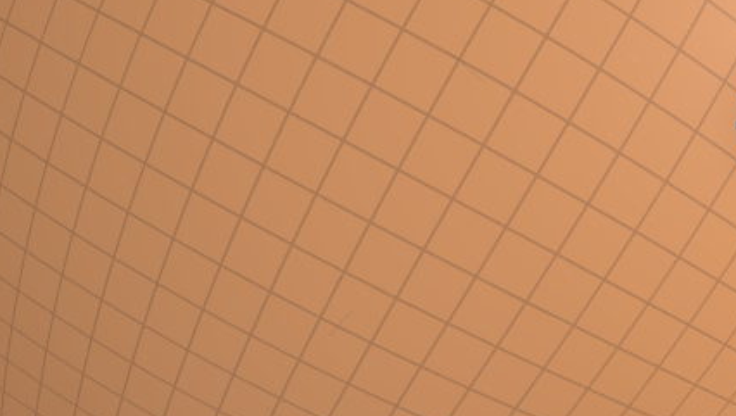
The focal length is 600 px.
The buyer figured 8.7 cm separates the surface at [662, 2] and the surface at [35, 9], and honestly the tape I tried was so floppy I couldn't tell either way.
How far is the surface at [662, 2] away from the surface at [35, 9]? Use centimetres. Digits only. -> 25.8
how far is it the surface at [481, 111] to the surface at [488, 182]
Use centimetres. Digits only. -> 2.7
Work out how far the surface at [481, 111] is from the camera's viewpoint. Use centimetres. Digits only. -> 21.5
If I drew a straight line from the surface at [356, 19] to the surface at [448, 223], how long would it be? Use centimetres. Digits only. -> 8.5
